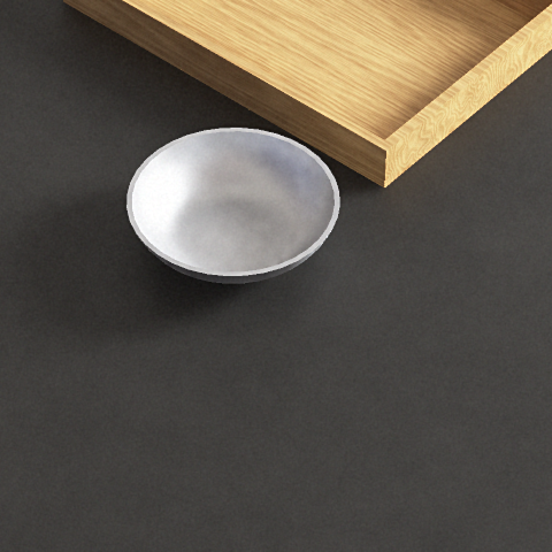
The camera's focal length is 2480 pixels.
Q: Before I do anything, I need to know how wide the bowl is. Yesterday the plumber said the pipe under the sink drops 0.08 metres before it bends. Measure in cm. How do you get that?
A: Depth ≈ 137.3 cm
Edges: (127, 205), (339, 205)
Span in pixels = 339 − 127 = 212 px
Actual span = depth × span in pixels ÷ focal length = 137.3 × 212 ÷ 2480 = 11.7 cm
